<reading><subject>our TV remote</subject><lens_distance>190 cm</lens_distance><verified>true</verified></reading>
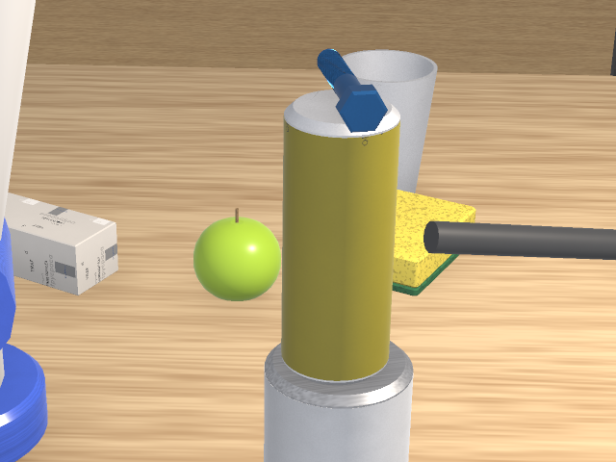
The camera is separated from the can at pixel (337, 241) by 63 cm.
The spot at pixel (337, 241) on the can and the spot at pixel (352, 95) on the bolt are 7 cm apart.
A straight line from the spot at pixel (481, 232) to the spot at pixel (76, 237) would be 28 cm long.
